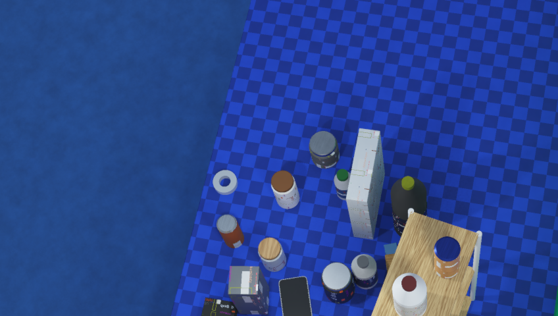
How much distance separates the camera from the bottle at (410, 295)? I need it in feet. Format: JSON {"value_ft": 7.7}
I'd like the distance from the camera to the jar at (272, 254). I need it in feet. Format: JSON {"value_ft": 9.8}
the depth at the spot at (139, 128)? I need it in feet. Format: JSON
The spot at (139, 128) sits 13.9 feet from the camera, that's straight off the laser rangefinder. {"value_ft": 13.9}
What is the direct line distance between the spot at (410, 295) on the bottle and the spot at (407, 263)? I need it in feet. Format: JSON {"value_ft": 0.6}
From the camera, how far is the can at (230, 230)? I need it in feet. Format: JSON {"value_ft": 9.9}
